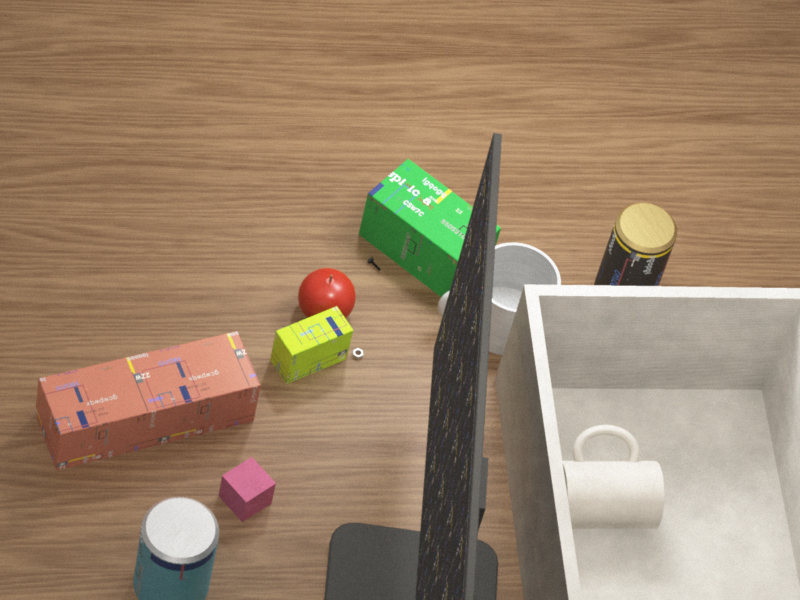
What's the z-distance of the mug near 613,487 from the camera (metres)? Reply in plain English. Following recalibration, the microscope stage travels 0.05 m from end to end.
The distance between the lens and the mug near 613,487 is 2.95 m.

